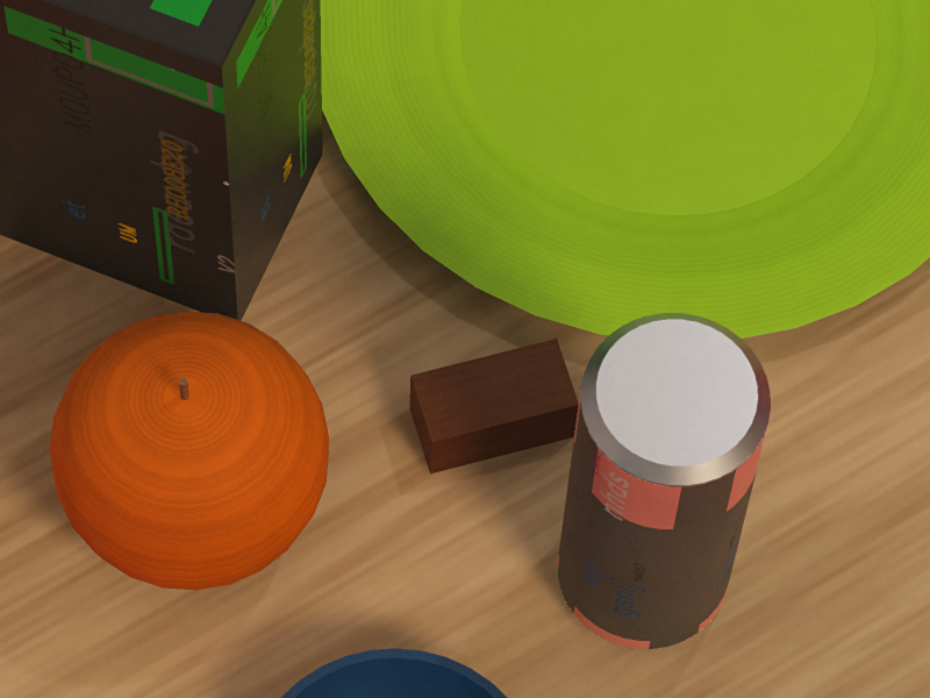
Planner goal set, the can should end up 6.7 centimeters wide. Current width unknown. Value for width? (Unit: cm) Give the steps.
Depth: about 104.0 cm
Edges: (571, 466), (750, 496)
Apparent size = sqrt((750 - 571)^2 + (496 - 466)^2) = 181 px
Focal length: about 3650 px
True size = depth * apparent size / focal length = 104.0 * 181 / 3650 = 5.2 cm
